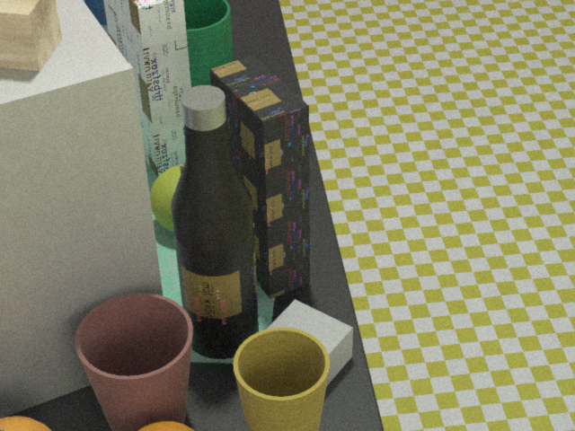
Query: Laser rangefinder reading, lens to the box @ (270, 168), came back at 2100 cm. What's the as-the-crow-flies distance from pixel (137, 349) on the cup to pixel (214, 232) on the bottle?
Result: Estimated: 11.7 cm.
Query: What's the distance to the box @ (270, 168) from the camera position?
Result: It looks closer to 80.5 cm, so I'd double-check that 2100 cm.
